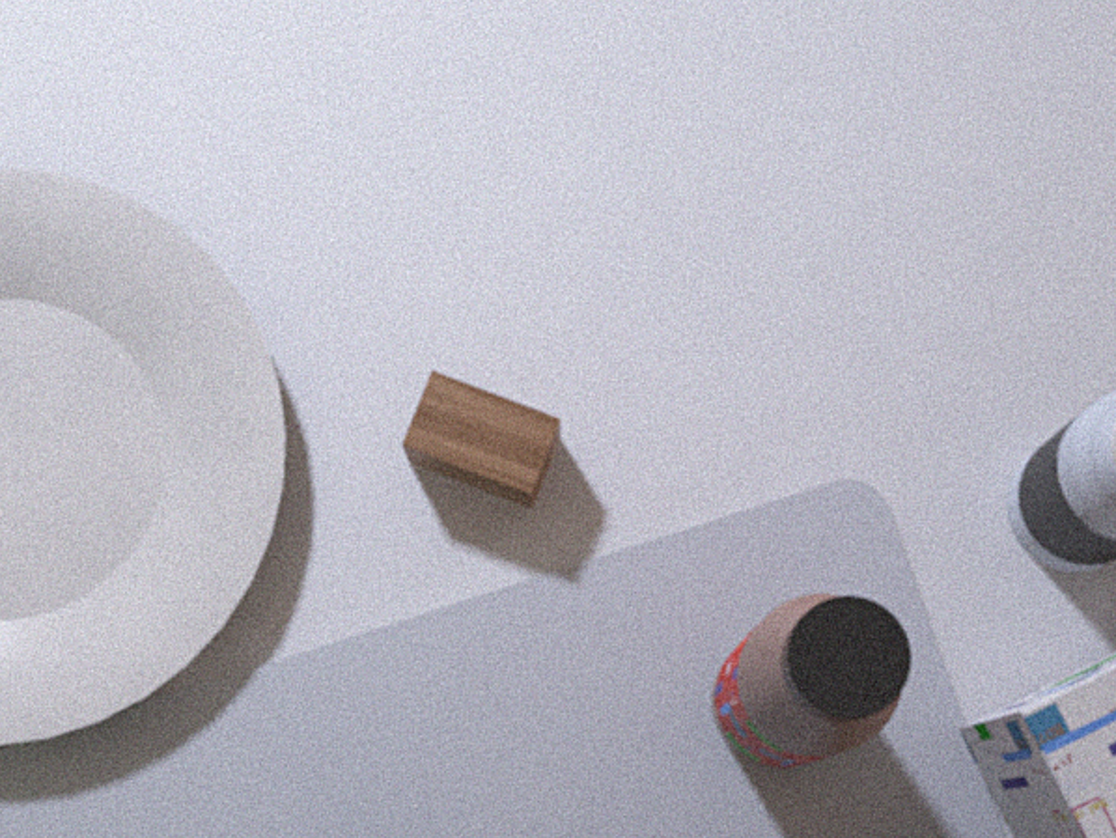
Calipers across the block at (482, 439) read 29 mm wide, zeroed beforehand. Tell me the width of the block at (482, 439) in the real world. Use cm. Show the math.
Real size = 2.9 cm, as given
There's nothing to calculate: the width is 2.9 cm.
